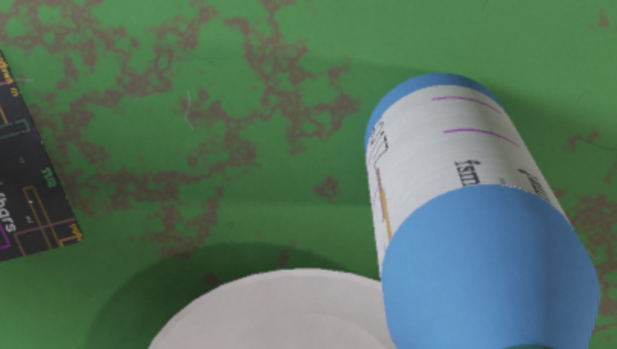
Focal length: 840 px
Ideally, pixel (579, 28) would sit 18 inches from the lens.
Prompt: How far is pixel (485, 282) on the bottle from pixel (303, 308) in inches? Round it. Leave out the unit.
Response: 6

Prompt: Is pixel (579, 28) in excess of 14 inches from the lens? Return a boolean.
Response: false

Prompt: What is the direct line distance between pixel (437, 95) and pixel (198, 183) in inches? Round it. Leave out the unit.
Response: 4

